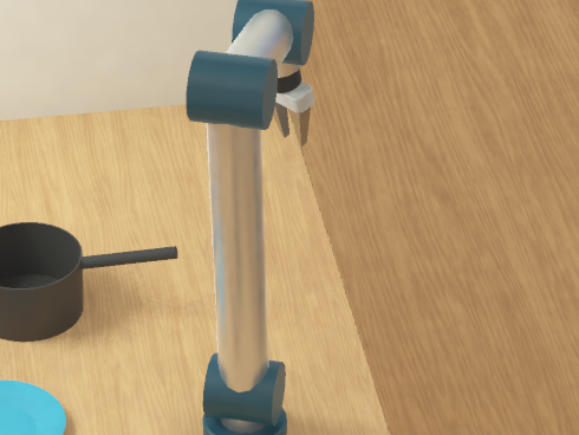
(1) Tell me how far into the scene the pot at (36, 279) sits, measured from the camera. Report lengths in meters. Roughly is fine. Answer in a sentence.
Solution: In camera coordinates, the pot at (36, 279) has a depth of 4.6 m.
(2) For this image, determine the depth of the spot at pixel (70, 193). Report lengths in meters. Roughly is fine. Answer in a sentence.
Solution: Relative to the camera, the spot at pixel (70, 193) sits at a depth of 4.9 m.
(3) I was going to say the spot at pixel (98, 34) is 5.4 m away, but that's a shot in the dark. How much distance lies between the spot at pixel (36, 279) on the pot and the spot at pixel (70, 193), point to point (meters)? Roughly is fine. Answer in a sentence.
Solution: As the crow flies, the spot at pixel (36, 279) on the pot to the spot at pixel (70, 193) is 0.3 m.
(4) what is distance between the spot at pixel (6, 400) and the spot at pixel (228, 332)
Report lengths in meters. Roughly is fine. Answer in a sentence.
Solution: The direct distance between the spot at pixel (6, 400) and the spot at pixel (228, 332) works out to 0.5 m.
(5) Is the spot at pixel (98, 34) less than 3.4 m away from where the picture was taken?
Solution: nope
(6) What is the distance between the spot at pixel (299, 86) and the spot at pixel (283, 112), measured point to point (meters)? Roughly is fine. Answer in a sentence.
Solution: The direct distance between the spot at pixel (299, 86) and the spot at pixel (283, 112) works out to 0.1 m.
